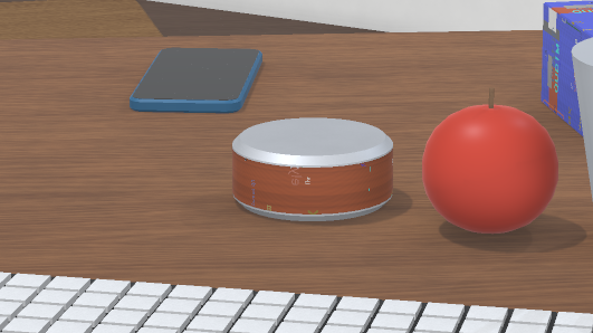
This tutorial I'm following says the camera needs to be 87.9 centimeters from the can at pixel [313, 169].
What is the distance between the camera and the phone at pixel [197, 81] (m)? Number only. 1.421
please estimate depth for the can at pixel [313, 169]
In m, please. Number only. 1.149
